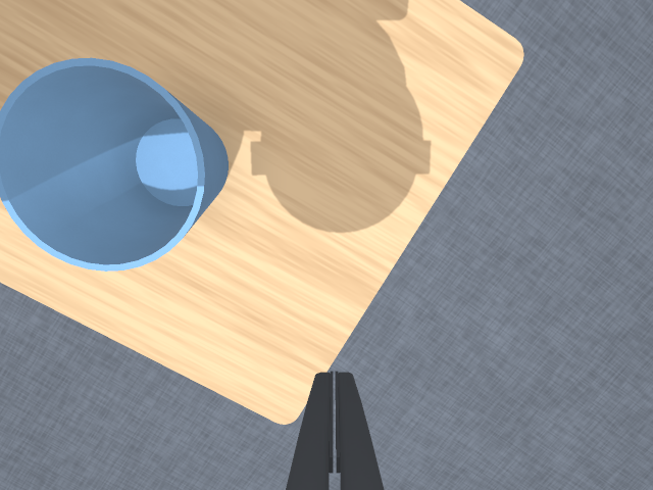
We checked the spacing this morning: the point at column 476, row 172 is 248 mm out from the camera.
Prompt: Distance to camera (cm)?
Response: 24.8 centimeters

